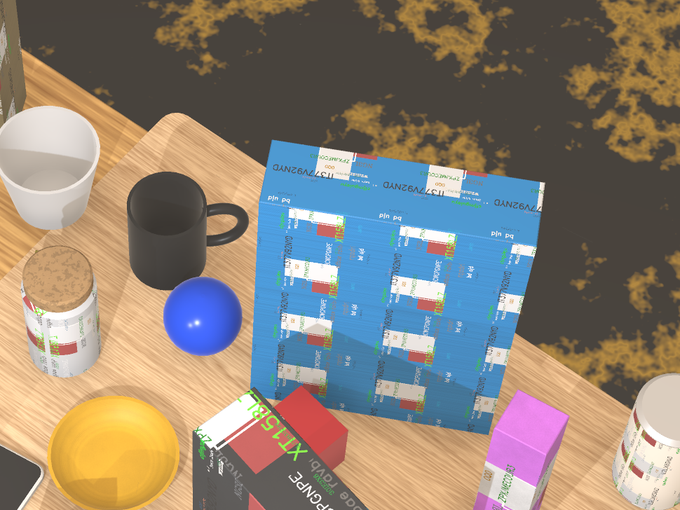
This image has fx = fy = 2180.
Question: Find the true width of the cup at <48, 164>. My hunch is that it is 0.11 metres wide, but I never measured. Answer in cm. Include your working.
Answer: Depth ≈ 184.8 cm
Endpoints: (6, 187), (99, 142)
Size in pixels = √((99 − 6)² + (187 − 142)²) = 103 px
Physical size = depth × size in pixels / focal length = 184.8 × 103 / 2180 = 8.7 cm
